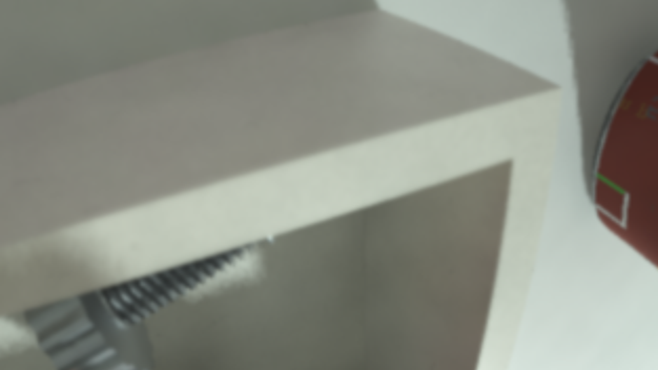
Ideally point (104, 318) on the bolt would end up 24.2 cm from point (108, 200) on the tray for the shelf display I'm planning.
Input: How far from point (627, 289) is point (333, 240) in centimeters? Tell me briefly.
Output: Just about 15.7 centimetres.
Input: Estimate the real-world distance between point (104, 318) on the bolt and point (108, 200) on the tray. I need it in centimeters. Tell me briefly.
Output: About 3.7 centimetres, straight-line.
